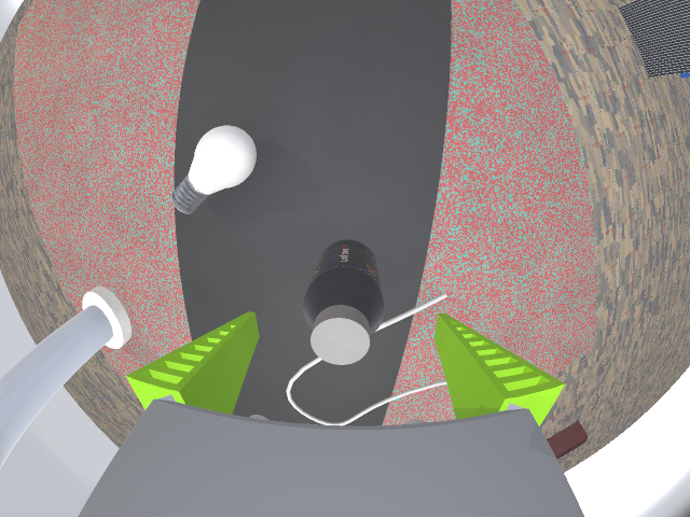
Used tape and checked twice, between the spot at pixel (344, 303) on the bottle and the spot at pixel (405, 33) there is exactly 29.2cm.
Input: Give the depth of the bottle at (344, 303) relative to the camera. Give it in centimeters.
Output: around 19.2cm
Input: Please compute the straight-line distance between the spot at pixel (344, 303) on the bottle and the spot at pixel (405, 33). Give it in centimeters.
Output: 29.2cm
